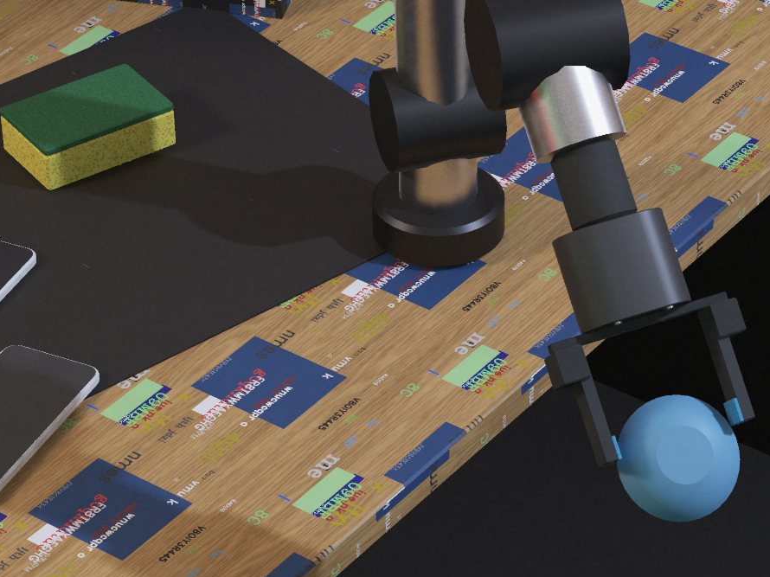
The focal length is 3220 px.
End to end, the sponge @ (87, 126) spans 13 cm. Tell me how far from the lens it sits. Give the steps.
Actual span = 13.0 cm, as given
Edges: (10, 154), (166, 98)
Span in the image = √((166 - 10)² + (154 - 98)²) = 166 px
Depth = focal length · actual span / span in the image = 3220 · 13.0 / 166 = 252.2 cm
